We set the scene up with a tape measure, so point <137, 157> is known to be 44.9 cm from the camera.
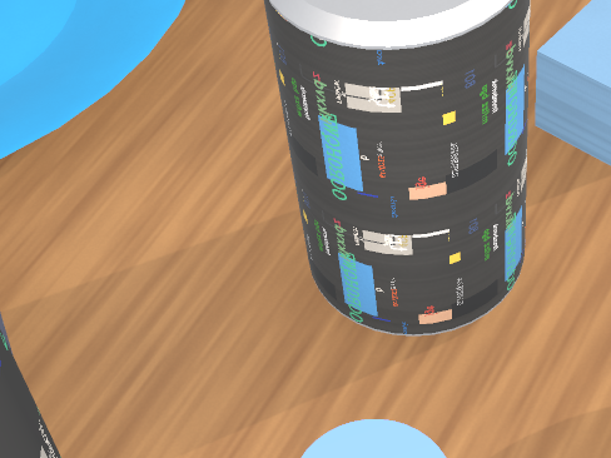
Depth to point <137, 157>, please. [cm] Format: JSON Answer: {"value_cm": 44.9}
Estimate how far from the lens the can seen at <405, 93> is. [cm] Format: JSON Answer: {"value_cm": 30.9}
